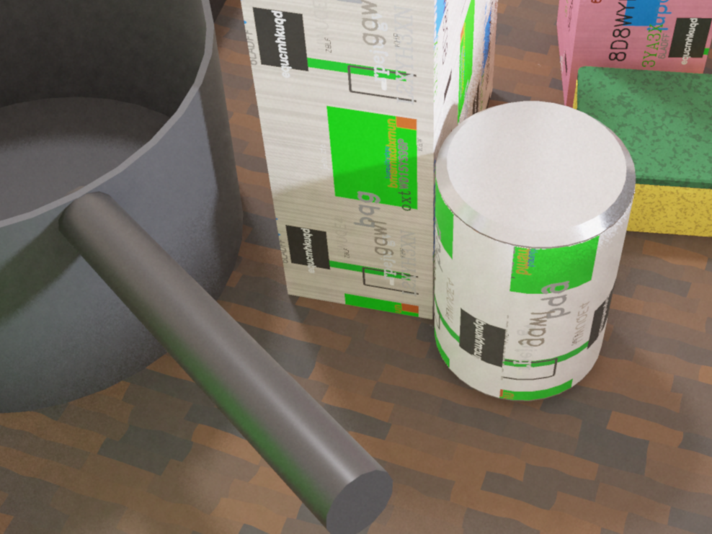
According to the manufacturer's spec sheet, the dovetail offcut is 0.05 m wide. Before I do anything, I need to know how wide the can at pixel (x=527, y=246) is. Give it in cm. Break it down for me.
Distance: about 41.8 cm
Endpoints: (435, 250), (620, 252)
Apparent size = sqrt((620 - 435)^2 + (252 - 250)^2) = 185 px
Focal length: about 1100 px
True size = distance * apparent size / focal length = 41.8 * 185 / 1100 = 7.0 cm
